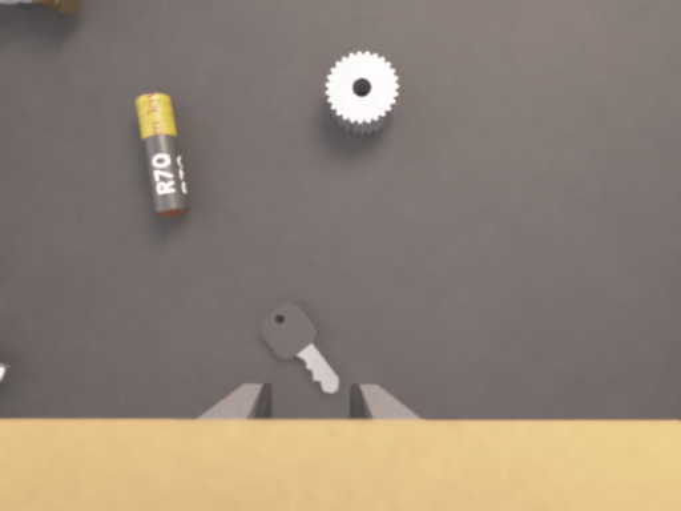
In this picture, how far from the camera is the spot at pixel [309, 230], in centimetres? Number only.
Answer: 23.1
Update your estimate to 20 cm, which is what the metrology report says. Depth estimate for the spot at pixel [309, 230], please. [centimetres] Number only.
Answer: 20
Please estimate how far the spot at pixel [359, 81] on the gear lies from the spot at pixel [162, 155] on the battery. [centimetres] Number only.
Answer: 7.5
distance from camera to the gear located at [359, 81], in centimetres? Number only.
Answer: 19
